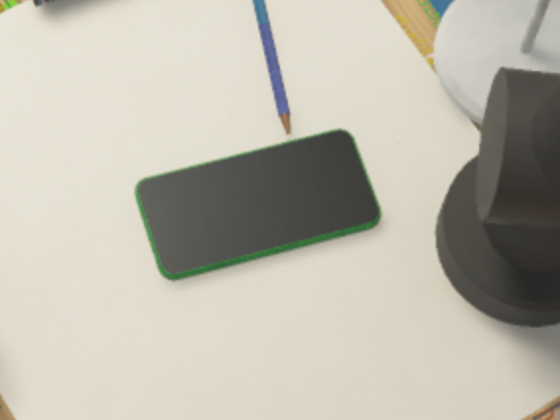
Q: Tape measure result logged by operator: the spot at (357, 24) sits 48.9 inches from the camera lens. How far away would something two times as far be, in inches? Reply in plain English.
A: Going by the figure you gave, it's 97.8 inches.
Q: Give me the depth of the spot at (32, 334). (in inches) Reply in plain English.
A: 44.5 inches.
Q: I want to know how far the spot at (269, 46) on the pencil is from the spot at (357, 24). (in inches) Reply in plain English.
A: It comes to 2.6 inches.
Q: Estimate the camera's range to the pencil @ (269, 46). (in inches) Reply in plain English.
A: The depth is 48 inches.
